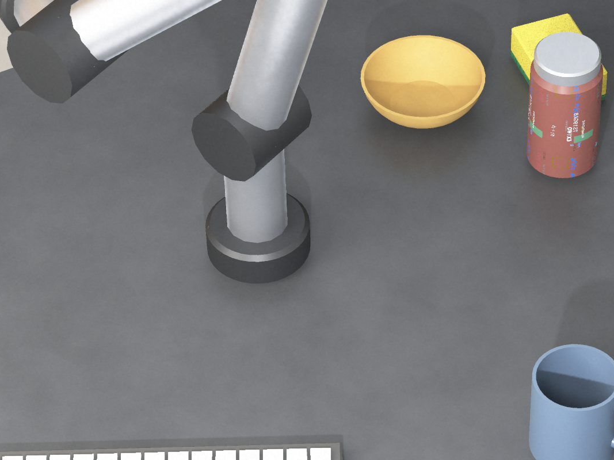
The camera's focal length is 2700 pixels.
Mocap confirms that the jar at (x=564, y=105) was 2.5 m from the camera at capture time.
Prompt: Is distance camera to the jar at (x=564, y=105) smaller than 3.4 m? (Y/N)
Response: Y.

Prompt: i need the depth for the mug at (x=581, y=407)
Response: 2.36 m.

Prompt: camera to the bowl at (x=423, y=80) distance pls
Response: 2.67 m.

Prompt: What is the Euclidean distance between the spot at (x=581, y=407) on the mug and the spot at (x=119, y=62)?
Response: 0.64 m.

